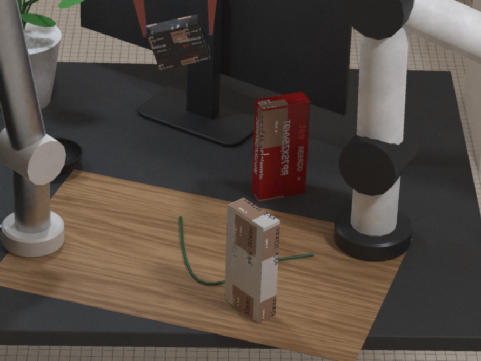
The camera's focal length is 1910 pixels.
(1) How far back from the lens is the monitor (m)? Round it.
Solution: 3.4m
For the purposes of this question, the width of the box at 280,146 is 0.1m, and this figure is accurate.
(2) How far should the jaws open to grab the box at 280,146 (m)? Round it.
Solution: 0.1m
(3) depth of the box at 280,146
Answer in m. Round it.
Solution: 3.5m
